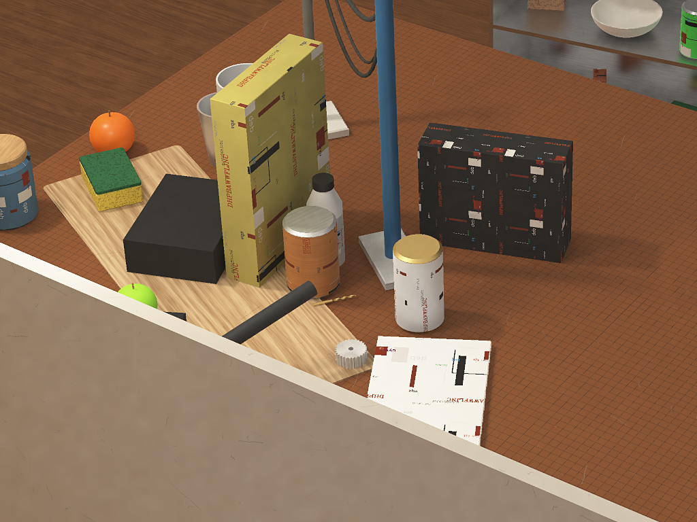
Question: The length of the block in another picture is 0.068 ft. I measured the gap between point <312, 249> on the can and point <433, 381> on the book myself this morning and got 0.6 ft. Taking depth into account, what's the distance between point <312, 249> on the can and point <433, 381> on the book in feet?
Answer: Point <312, 249> on the can and point <433, 381> on the book are 0.6 ft apart.

